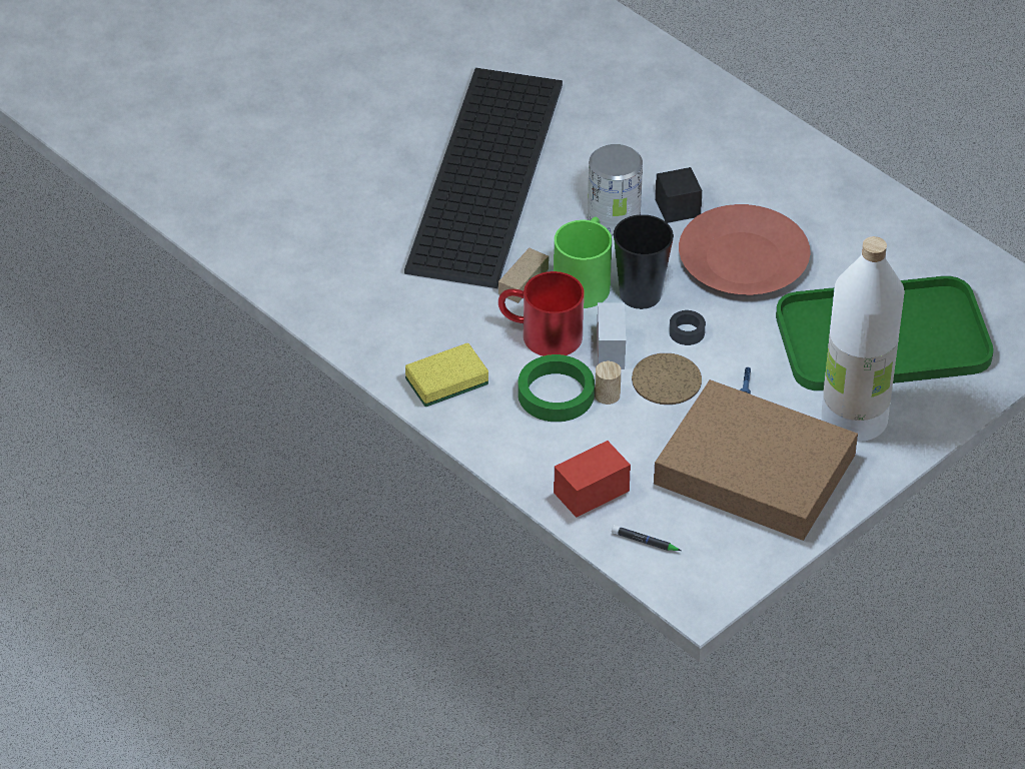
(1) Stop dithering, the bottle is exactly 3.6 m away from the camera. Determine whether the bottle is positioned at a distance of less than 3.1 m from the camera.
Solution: no
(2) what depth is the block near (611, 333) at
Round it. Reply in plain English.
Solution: That's 3.8 m.
